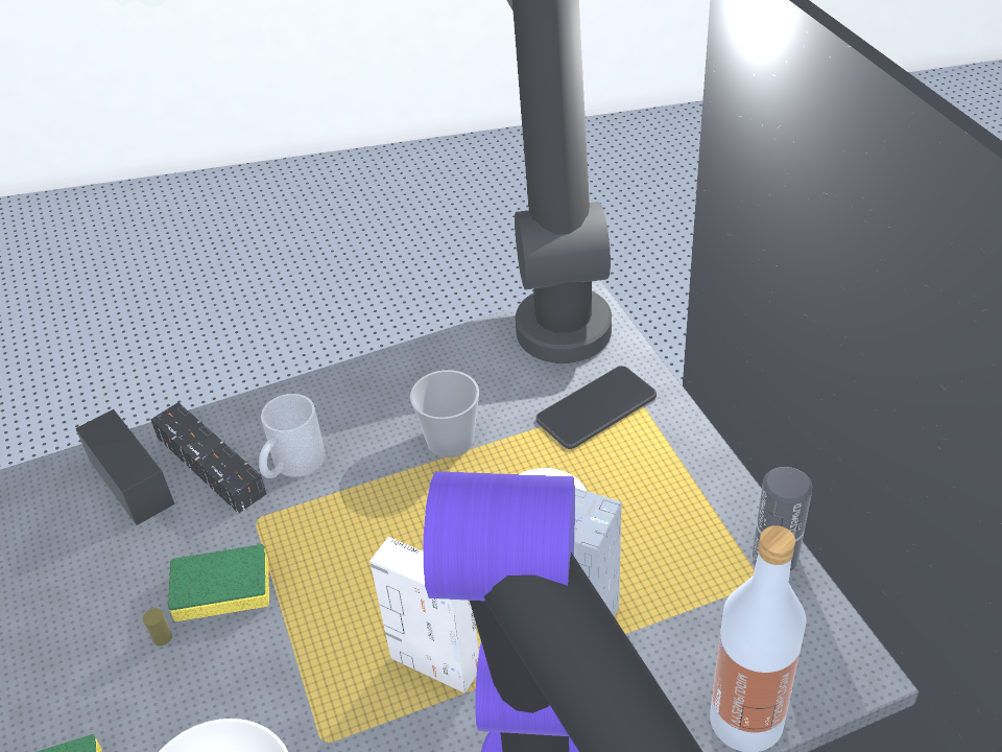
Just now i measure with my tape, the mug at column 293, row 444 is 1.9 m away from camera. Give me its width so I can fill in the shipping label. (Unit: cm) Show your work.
Depth = 190.0 cm (given)
Edges: (266, 436), (320, 436)
Apparent size = 320 − 266 = 54 px
Focal length ≈ 1180 px
Real size = depth × apparent size ÷ focal length = 190.0 × 54 ÷ 1180 = 8.7 cm
